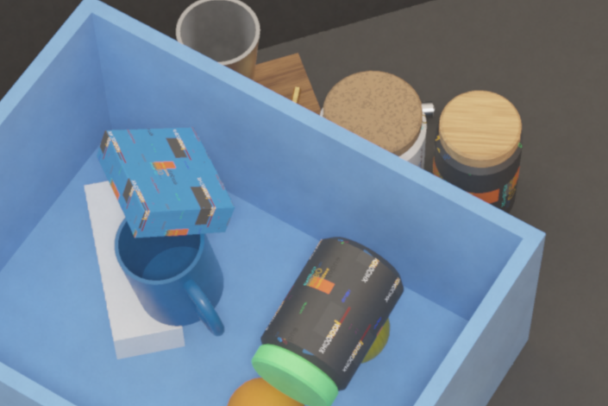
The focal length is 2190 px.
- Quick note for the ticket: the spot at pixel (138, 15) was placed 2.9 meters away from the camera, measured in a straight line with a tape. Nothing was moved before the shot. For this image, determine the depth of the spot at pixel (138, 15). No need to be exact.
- It's 2.9 meters away.
